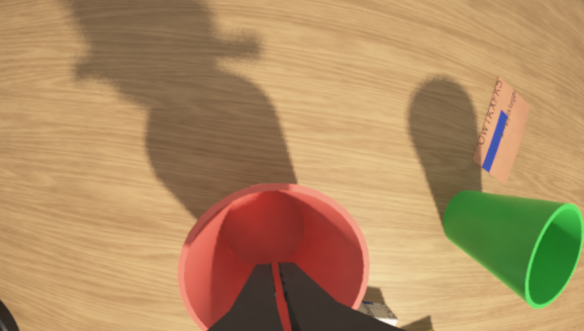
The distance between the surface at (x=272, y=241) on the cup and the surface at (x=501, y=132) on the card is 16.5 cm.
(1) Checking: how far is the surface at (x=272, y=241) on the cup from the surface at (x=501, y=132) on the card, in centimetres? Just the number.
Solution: 16.5
